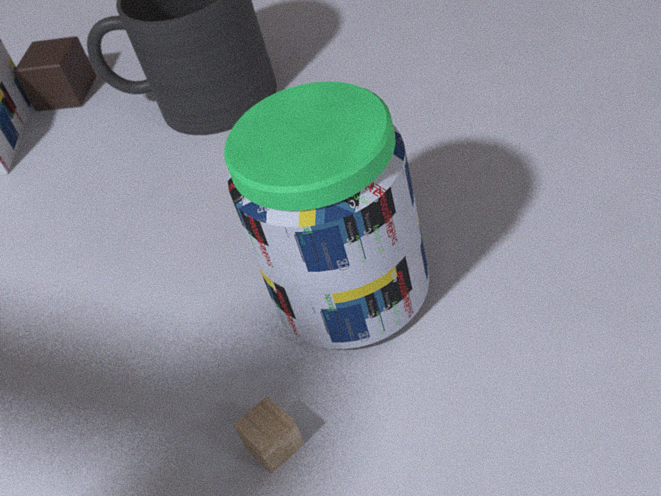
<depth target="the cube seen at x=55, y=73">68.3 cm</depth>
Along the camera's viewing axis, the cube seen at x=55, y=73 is 68.3 cm out.
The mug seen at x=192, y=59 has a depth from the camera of 59.5 cm.
